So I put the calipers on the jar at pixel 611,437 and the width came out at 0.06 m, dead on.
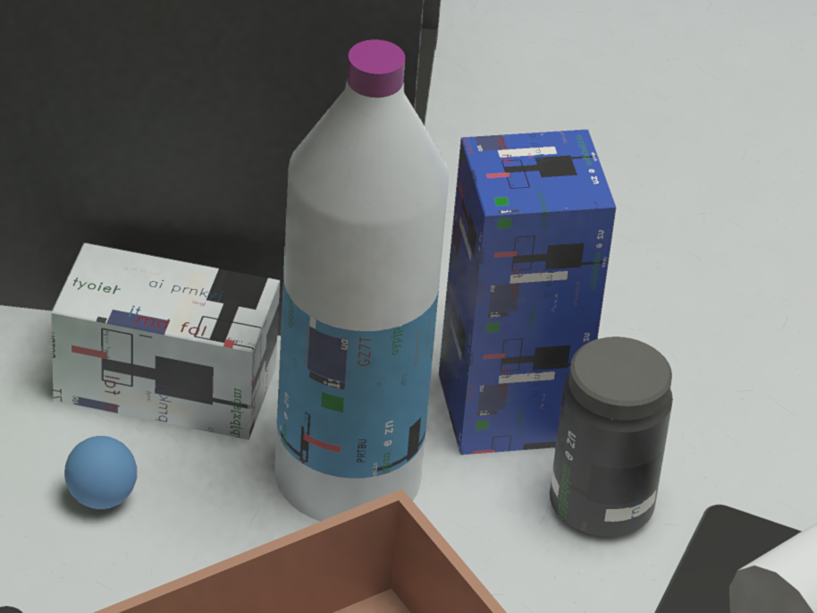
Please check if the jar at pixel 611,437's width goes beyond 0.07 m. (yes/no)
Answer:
no
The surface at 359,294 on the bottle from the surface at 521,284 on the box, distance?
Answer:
about 0.12 m
